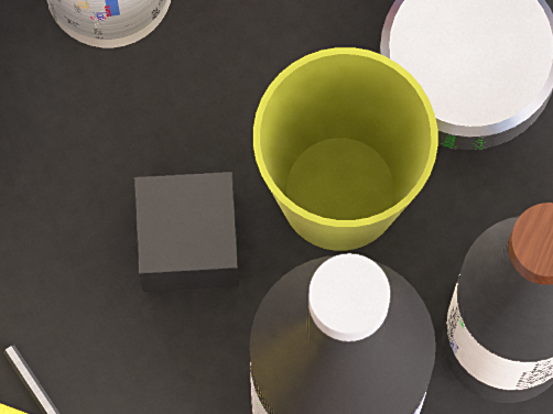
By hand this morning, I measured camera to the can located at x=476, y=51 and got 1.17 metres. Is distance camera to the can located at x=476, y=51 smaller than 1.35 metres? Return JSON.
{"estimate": true}

